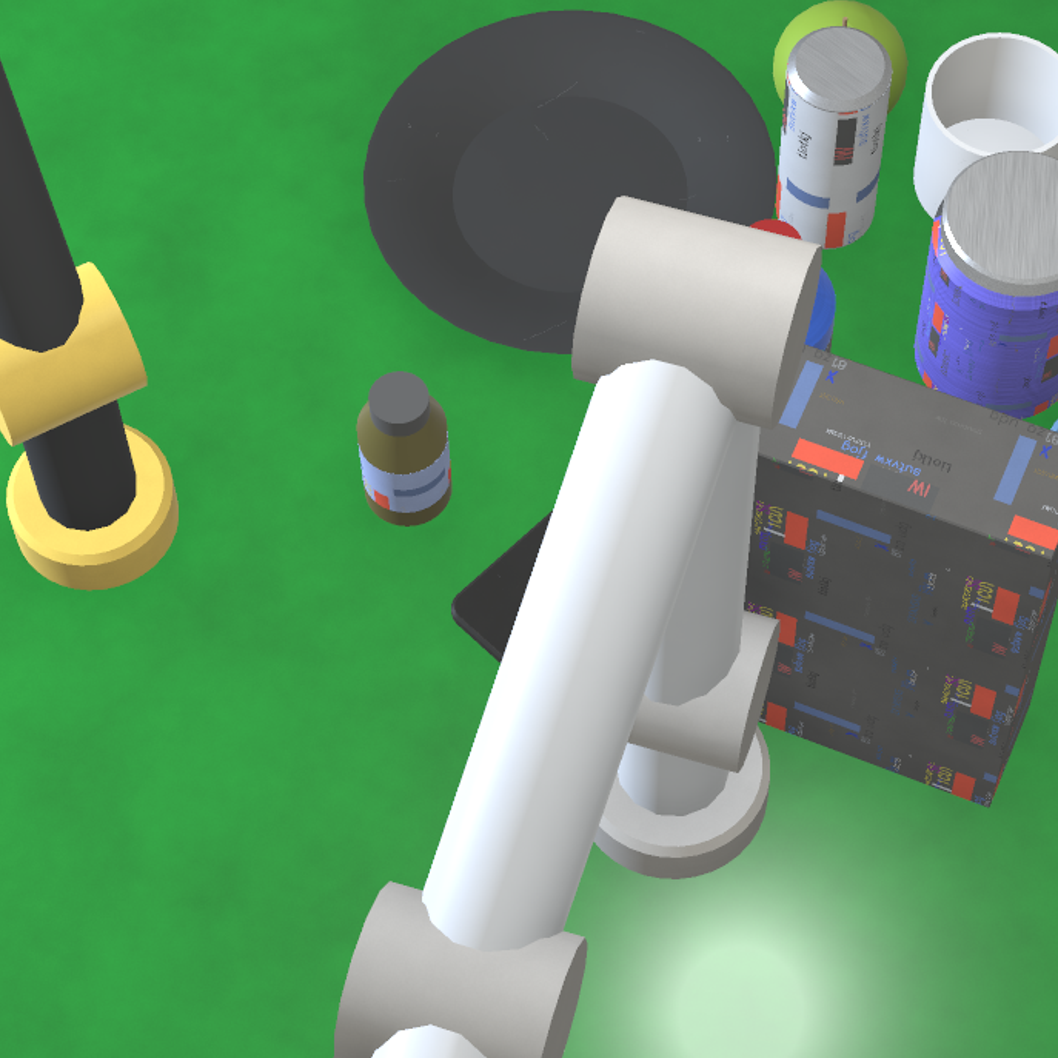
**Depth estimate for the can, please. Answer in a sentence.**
The camera is 169 cm from the can.

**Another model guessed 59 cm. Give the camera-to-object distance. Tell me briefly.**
169 cm.

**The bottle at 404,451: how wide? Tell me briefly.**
Looks like 4 cm.

